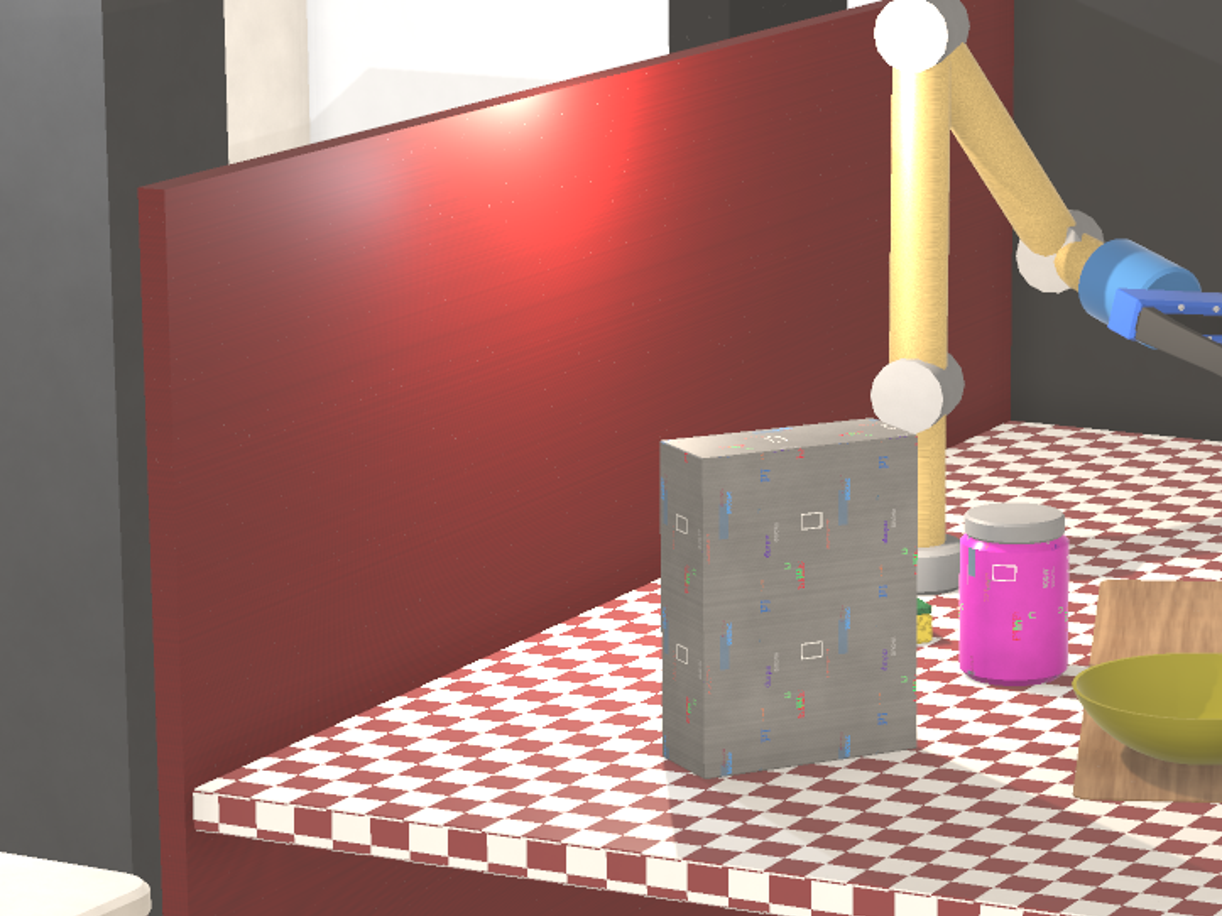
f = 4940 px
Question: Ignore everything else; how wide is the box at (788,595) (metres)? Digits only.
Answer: 0.17

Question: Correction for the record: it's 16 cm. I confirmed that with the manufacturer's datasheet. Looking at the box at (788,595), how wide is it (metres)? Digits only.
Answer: 0.16

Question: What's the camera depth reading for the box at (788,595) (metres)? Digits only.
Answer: 3.03

